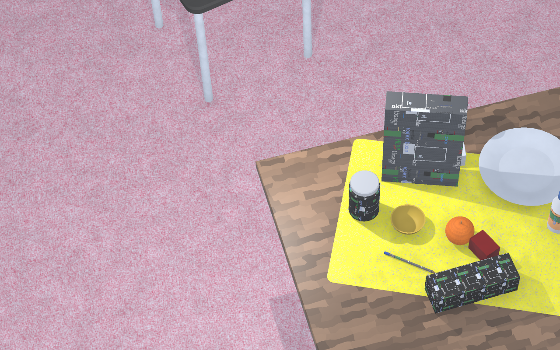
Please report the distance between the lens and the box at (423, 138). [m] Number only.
3.16
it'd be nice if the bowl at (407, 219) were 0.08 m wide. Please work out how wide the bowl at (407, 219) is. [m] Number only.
0.09
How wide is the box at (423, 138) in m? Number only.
0.19
